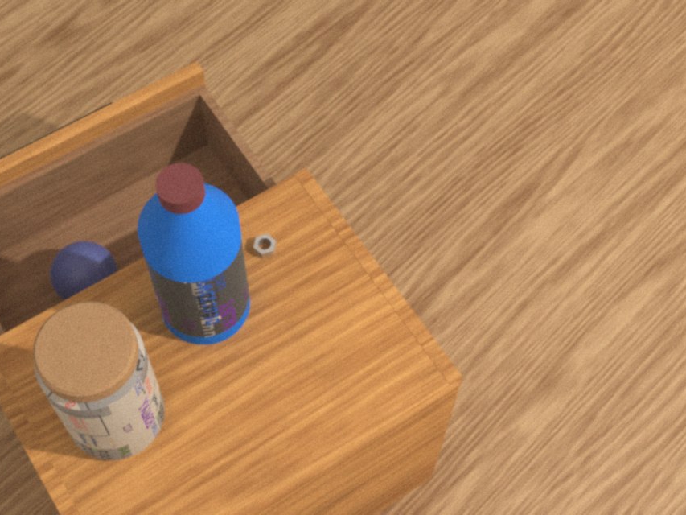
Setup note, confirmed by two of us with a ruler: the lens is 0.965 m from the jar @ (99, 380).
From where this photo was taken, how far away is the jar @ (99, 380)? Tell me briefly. The jar @ (99, 380) has a depth from the camera of 0.965 m.
